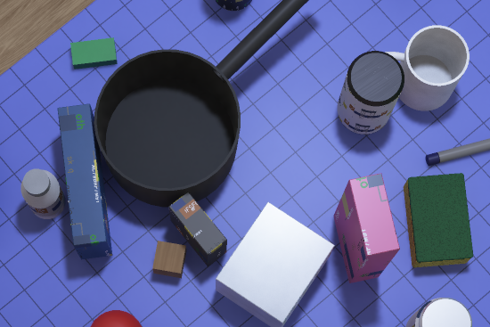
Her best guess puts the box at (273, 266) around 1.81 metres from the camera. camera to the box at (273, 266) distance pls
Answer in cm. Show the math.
Real span ≈ 9.3 cm
Edge pixels: (239, 244), (307, 289)
Span in pixels = √((307 - 239)² + (289 - 244)²) = 82 px
Focal length ≈ 1250 px
Depth = focal length · real span / span in pixels = 1250 · 9.3 / 82 = 141.8 cm
